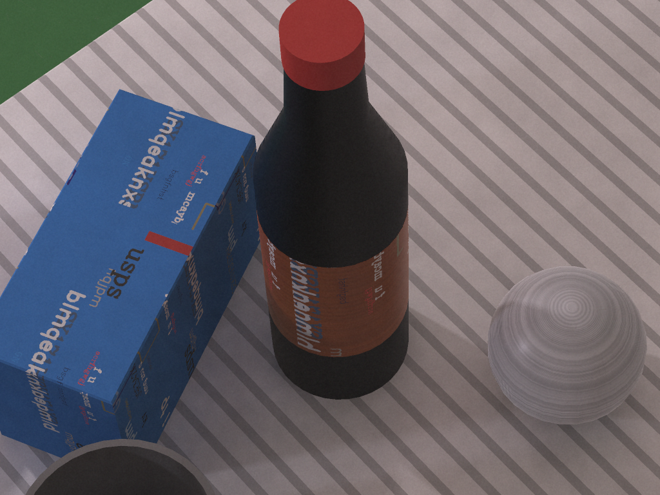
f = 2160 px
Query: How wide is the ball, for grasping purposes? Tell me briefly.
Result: Probably around 6.5 cm.
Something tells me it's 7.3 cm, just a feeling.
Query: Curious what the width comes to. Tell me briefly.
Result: Roughly 6.5 cm.
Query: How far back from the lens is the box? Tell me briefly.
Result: About 87.9 cm from the camera.
